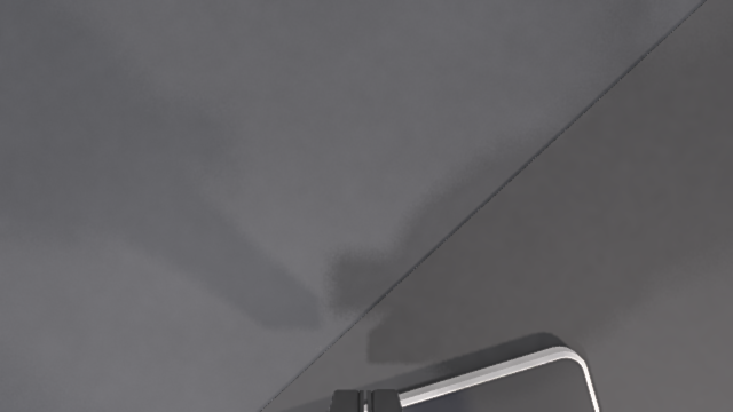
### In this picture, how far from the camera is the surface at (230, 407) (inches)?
7.5

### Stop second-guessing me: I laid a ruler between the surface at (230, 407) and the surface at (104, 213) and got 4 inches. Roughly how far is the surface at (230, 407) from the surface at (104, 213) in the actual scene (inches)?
4

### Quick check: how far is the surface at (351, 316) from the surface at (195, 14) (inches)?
5.6

